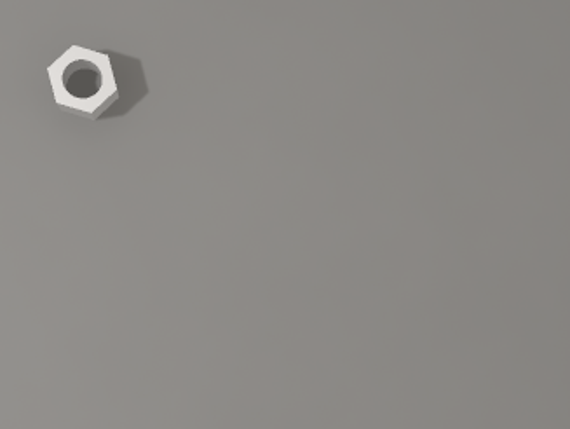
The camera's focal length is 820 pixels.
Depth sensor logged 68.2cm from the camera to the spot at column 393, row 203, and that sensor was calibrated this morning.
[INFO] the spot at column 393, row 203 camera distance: 68.2cm
